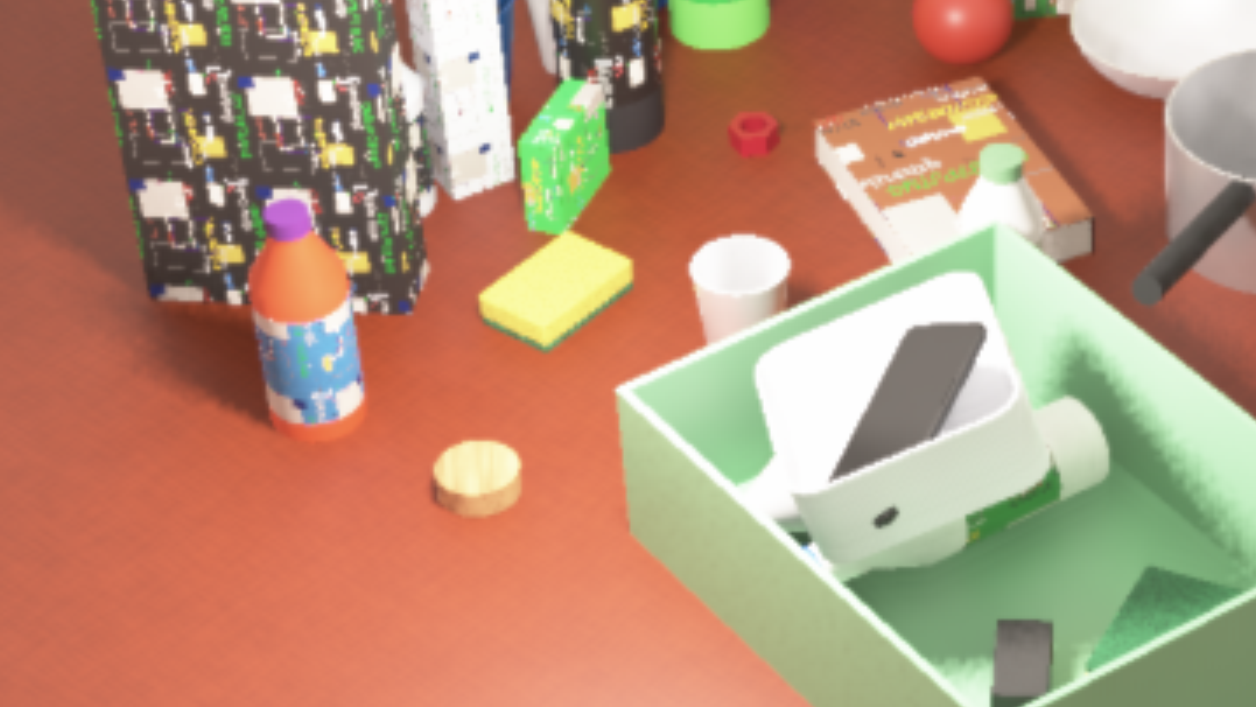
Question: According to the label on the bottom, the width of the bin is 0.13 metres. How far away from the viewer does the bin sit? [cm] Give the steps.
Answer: Actual size ≈ 13.0 cm, as given
Opposite edges: (782, 467), (1017, 369)
Apparent size = √((1017 − 782)² + (467 − 369)²) = 255 px
Focal length ≈ 4010 px
Depth = focal length × actual size / apparent size = 4010 × 13.0 / 255 = 204.4 cm
